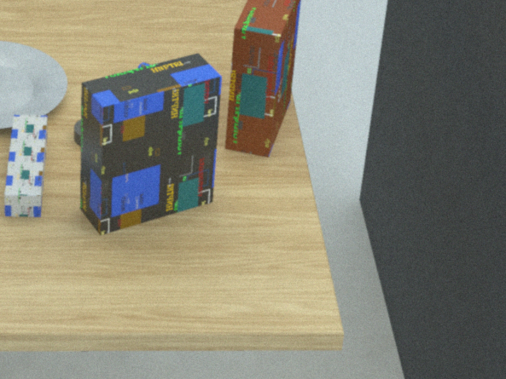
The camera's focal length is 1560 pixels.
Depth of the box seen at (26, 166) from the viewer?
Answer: 6.8 feet.
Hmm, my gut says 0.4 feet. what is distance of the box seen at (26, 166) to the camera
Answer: 6.8 feet.
